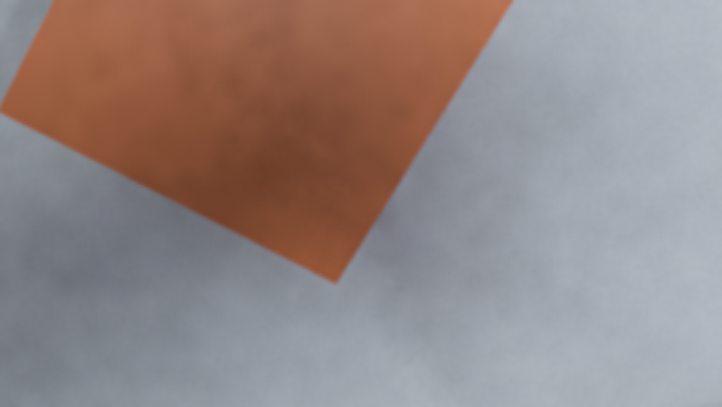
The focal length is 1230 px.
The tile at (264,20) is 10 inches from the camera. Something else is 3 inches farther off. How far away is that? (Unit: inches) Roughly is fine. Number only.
13

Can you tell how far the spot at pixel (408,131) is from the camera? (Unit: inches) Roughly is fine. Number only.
10

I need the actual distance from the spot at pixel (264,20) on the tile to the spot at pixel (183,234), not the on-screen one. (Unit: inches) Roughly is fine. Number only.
2

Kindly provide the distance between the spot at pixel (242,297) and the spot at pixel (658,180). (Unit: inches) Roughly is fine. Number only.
4

